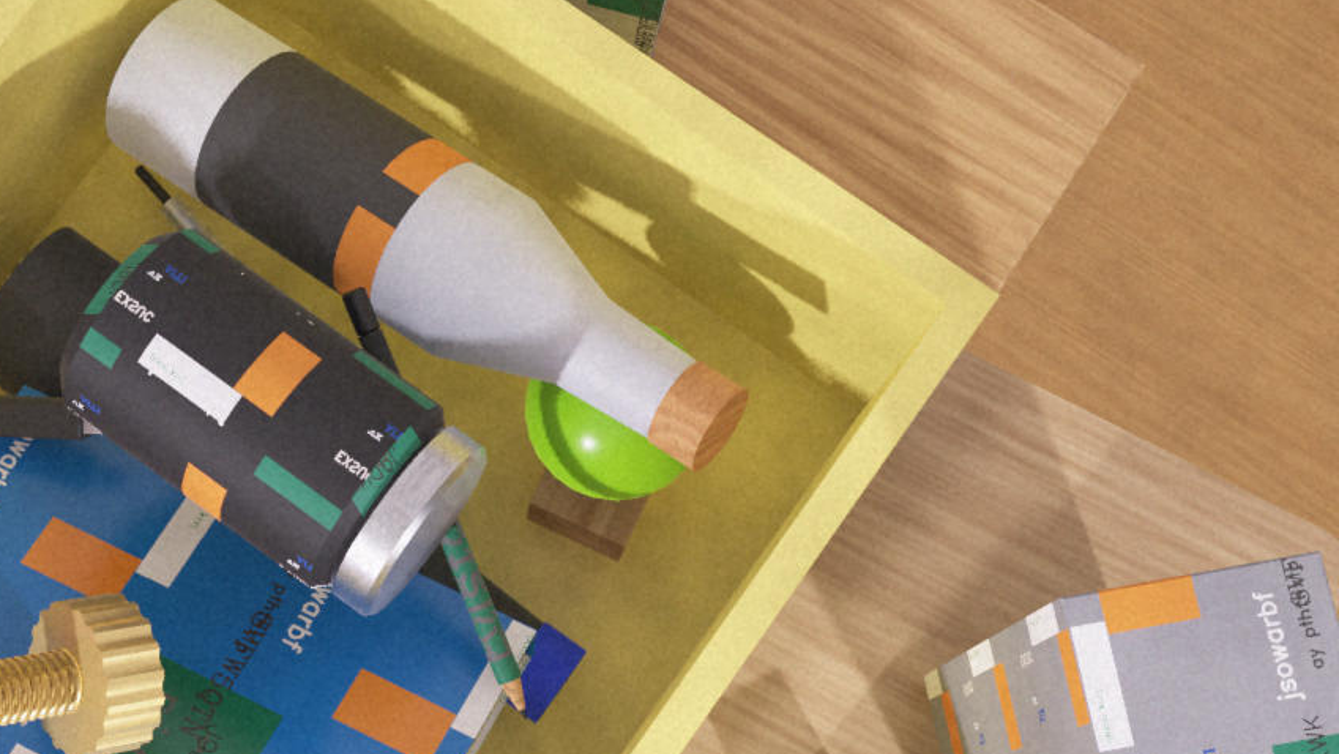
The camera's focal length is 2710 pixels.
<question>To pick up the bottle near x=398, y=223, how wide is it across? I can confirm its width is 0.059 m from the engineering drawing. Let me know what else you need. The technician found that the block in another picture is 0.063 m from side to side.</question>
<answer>0.059 m</answer>
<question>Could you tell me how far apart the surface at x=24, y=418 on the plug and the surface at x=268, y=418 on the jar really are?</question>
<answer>around 0.129 m</answer>
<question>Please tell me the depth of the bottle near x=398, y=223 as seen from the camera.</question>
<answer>around 0.864 m</answer>
